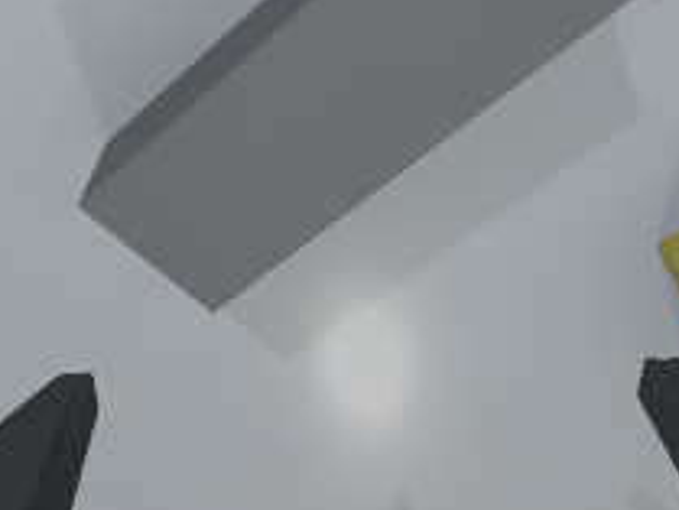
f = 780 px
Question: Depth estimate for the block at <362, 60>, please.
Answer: I'd say 174 mm.

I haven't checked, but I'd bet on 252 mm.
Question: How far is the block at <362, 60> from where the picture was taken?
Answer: Estimated at 174 mm.

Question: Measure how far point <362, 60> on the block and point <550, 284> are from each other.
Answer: Approximately 122 mm.

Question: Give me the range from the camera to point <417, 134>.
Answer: Looks like 187 mm.

